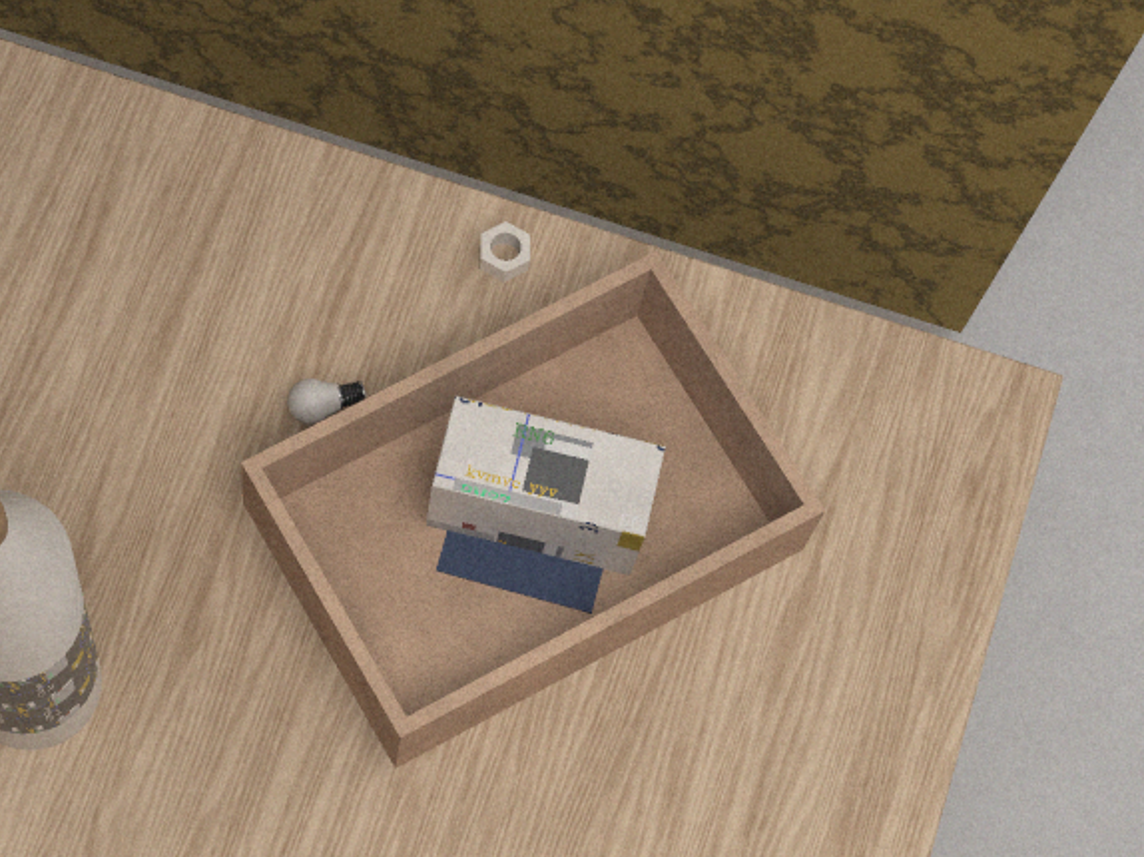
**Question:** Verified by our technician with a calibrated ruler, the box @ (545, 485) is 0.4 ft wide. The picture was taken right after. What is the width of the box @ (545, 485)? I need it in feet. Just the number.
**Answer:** 0.4

